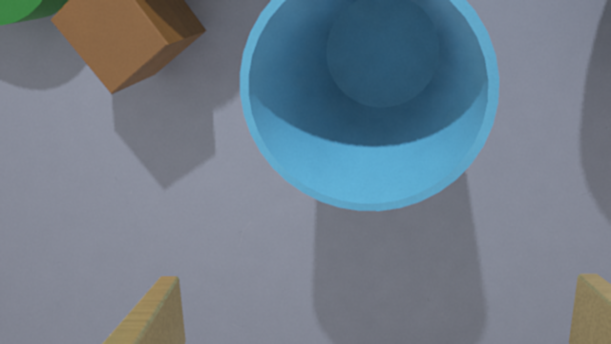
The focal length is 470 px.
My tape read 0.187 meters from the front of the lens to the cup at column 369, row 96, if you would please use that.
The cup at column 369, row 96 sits 0.187 meters from the camera.
